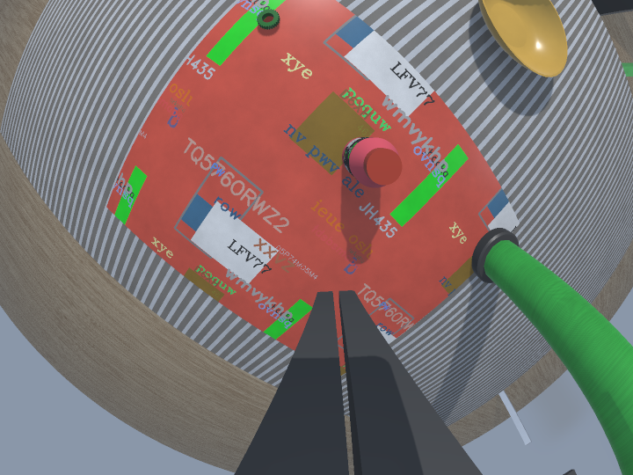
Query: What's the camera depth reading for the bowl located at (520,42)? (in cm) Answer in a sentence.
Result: The range from the camera to the bowl located at (520,42) is 20.2 centimeters.
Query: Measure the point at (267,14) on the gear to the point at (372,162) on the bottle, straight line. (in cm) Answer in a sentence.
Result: Measured point to point, the point at (267,14) on the gear and the point at (372,162) on the bottle are 22.1 centimeters apart.
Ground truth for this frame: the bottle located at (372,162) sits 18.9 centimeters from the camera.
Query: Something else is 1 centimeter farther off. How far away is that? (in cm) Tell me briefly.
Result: That would be 19.9 centimeters.
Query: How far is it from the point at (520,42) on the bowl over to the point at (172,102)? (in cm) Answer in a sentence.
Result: The 3D distance between the point at (520,42) on the bowl and the point at (172,102) comes to 49.5 centimeters.
